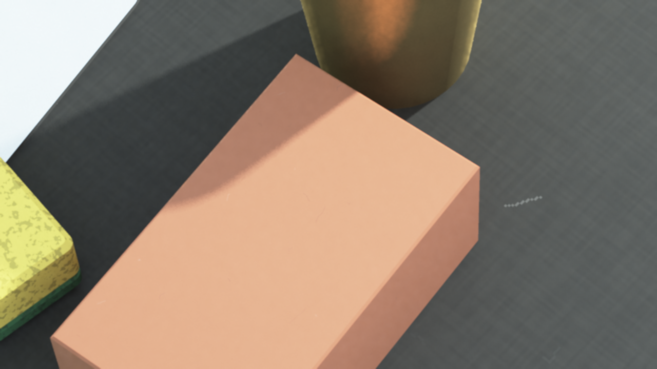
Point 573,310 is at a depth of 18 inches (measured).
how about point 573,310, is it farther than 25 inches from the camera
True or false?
False.
